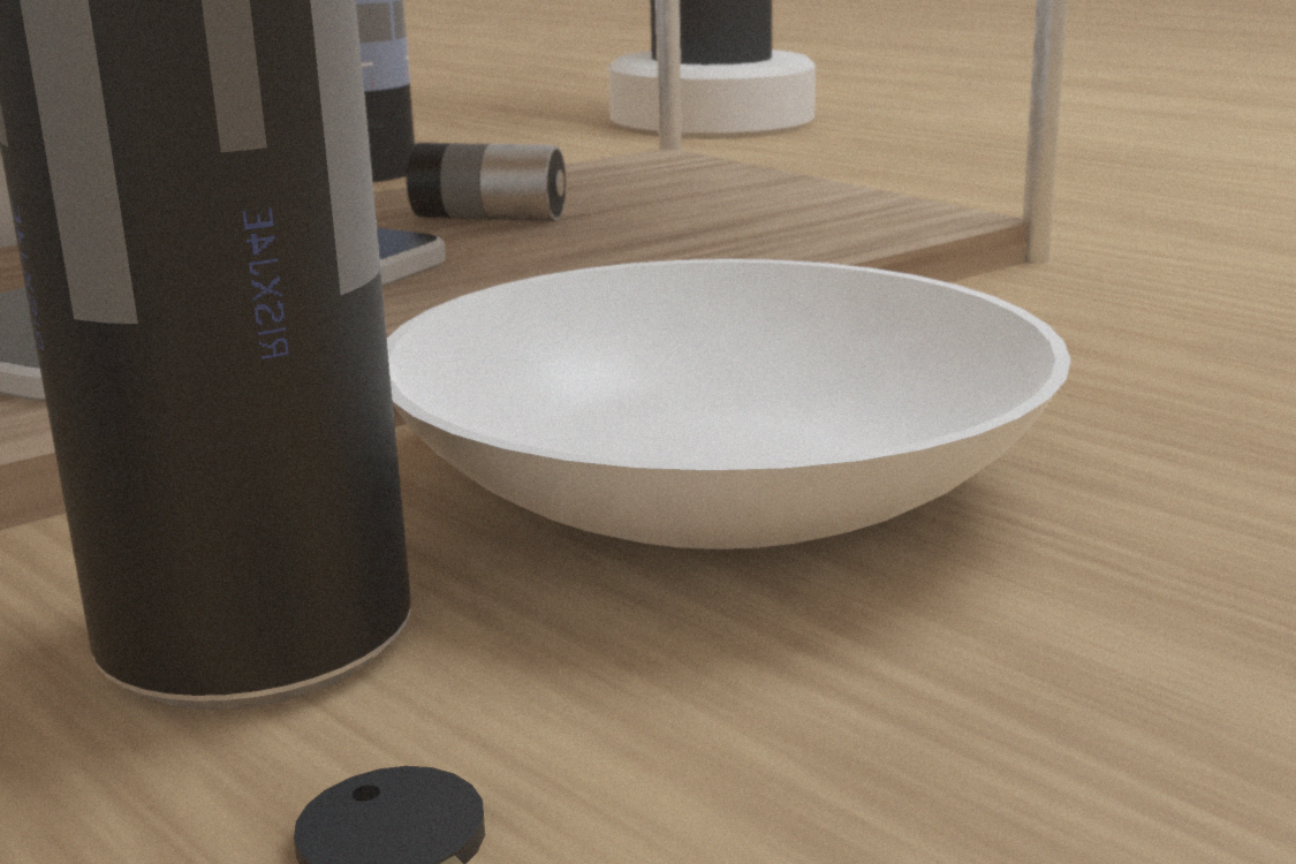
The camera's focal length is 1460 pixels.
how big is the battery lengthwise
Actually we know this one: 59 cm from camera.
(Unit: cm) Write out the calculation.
Depth = 59.0 cm (from the question)
Edges: (406, 179), (565, 183)
Size in pixels = sqrt((565 - 406)**2 + (183 - 179)**2) = 159 px
Actual size = depth * size in pixels / focal length = 59.0 * 159 / 1460 = 6.4 cm
